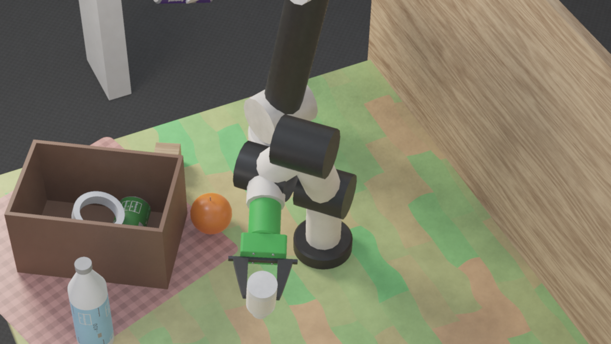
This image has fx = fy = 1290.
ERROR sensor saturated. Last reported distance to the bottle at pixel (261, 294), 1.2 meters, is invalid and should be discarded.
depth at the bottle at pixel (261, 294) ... 2.17 meters.
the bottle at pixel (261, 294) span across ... 0.05 meters.
